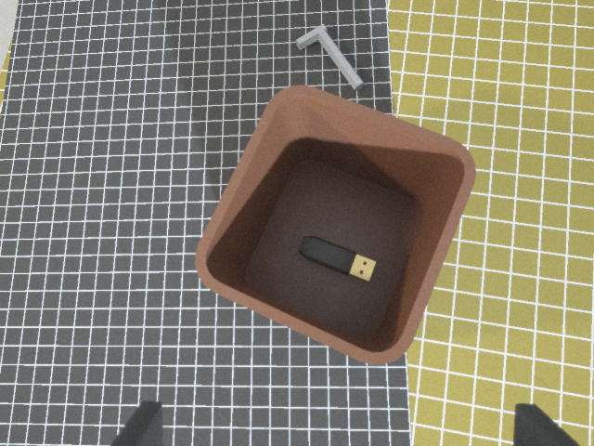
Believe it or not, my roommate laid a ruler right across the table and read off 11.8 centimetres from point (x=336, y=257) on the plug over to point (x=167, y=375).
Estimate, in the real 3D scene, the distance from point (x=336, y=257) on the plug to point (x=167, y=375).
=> 11.8 centimetres
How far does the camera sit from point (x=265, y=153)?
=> 19.2 centimetres
